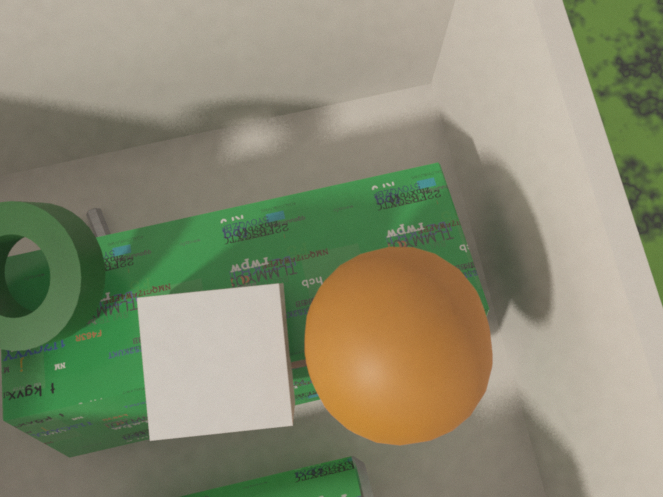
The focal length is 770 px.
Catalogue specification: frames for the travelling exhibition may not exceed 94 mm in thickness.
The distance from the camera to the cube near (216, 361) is 267 mm.
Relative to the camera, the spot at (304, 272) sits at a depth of 320 mm.
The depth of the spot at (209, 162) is 416 mm.
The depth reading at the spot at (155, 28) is 309 mm.
